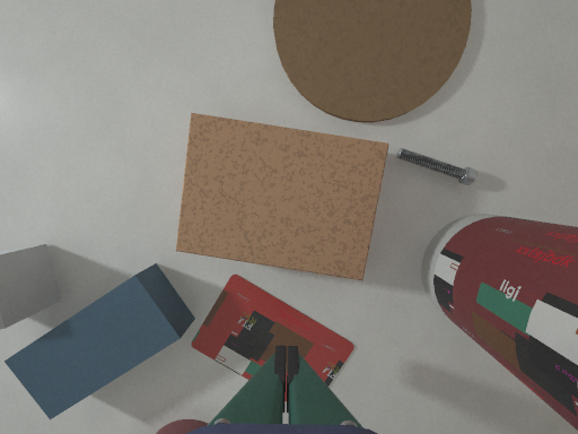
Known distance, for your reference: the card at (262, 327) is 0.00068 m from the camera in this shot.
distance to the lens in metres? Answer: I think there's been a mix-up: it looks like 0.169 m, not 0.00068 m.
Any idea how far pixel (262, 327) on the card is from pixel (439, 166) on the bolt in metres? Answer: 0.136 m
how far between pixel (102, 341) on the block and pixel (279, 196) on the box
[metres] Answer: 0.123 m
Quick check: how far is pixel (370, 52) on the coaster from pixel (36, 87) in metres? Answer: 0.186 m
